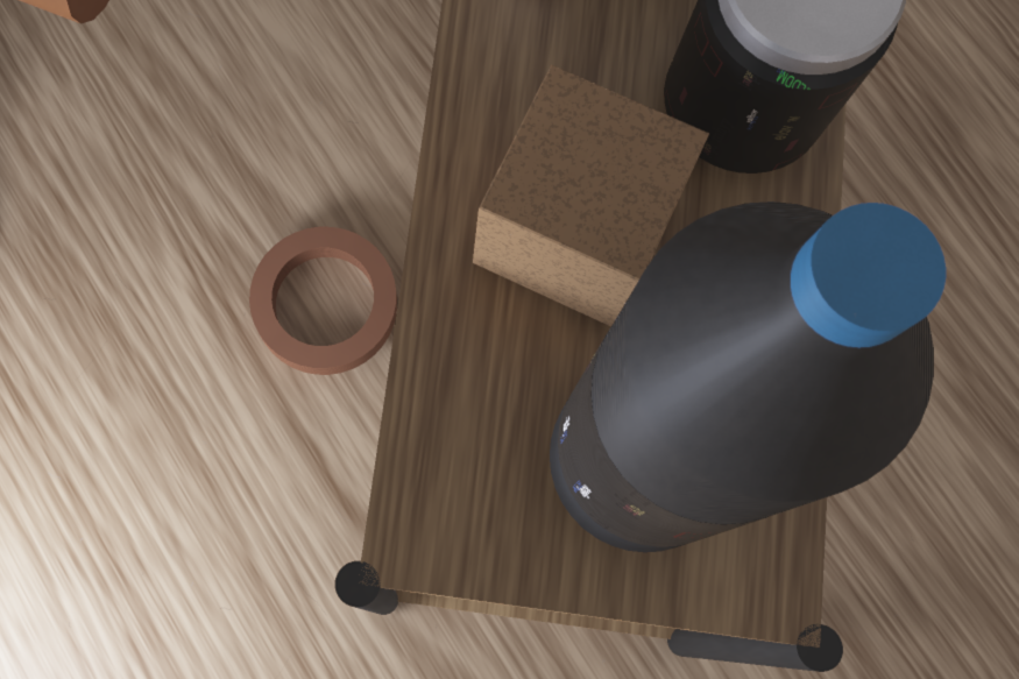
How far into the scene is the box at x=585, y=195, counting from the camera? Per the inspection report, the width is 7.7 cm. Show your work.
Real size ≈ 7.7 cm (given)
Edges: (504, 158), (663, 231)
Apparent size = √((663 - 504)² + (231 - 158)²) = 175 px
Focal length ≈ 1200 px
Distance from the camera = focal length · real size / apparent size = 1200 · 7.7 / 175 = 52.8 cm
